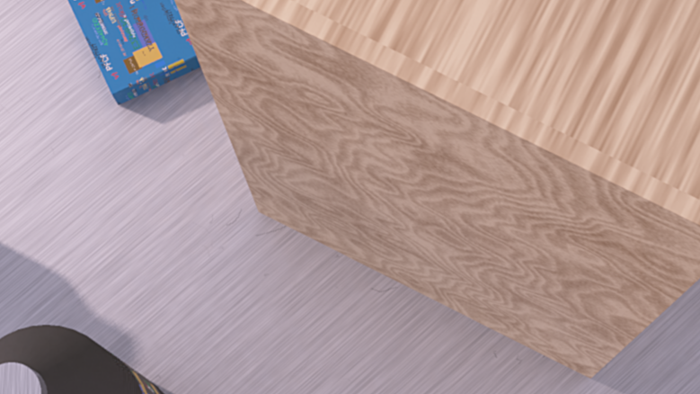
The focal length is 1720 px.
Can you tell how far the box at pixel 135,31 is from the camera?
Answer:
118 centimeters
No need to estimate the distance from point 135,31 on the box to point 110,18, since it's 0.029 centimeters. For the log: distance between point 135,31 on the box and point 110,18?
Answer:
It looks closer to 2 centimeters, so I'd double-check that 0.029 centimeters.
